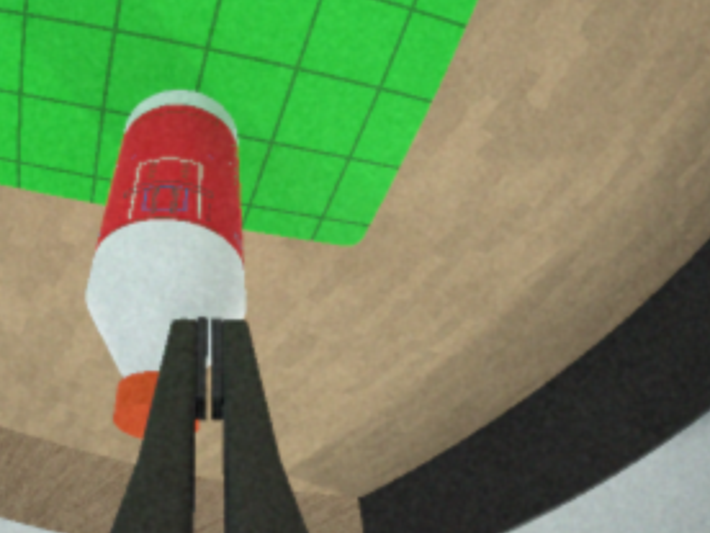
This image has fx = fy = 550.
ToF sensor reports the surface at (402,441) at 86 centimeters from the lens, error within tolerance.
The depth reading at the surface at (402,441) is 86 centimeters.
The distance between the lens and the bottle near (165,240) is 24.9 centimeters.
